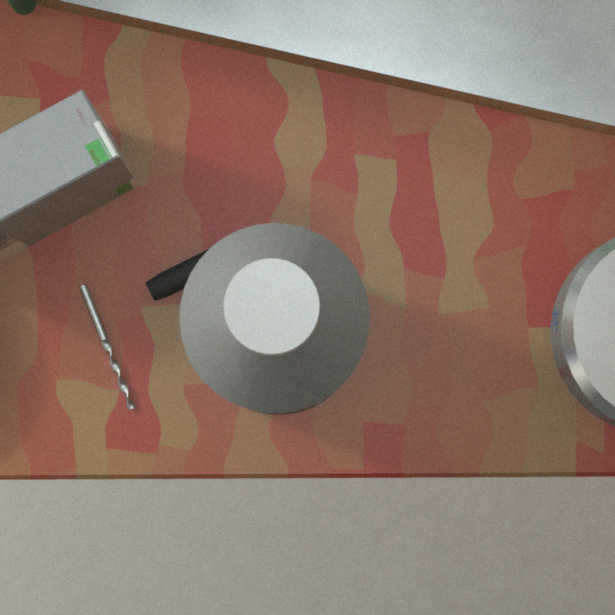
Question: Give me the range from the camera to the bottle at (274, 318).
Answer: 46 cm.

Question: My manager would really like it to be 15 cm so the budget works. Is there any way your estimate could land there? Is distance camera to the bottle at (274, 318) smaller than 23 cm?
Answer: No.

